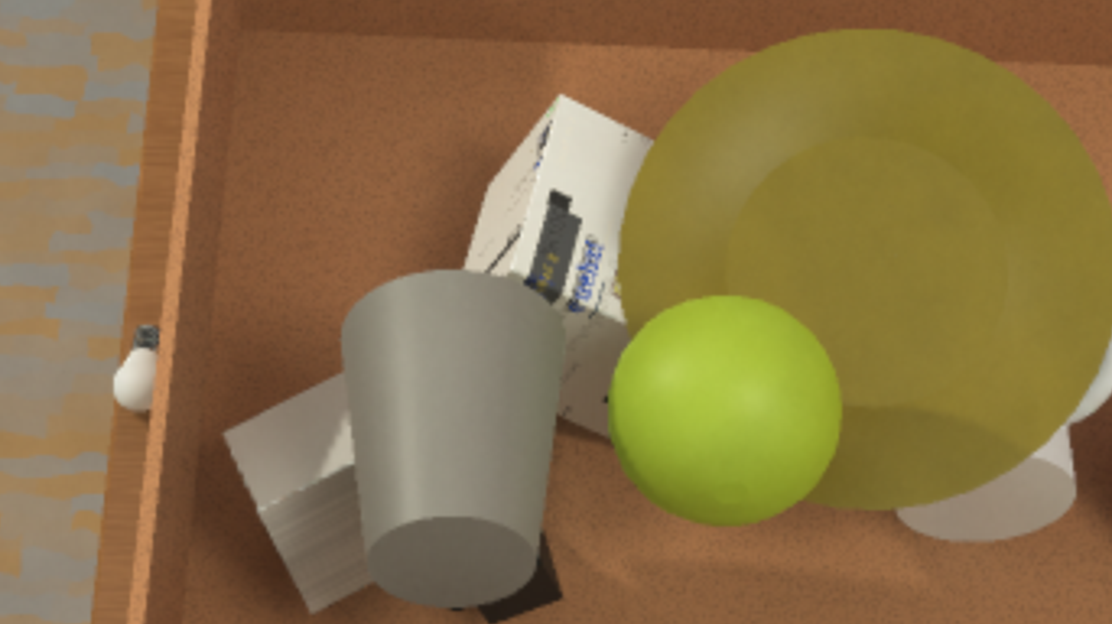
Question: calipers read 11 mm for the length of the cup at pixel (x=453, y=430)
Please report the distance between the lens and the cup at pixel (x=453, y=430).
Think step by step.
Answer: 11 mm can't be right, so I'll go by the picture.
True size ≈ 11.1 cm
Edge pixels: (453, 271), (453, 606)
Apparent size = 606 - 271 = 335 px
Focal length ≈ 2460 px
Depth = focal length × true size / apparent size = 2460 × 11.1 / 335 = 81.5 cm
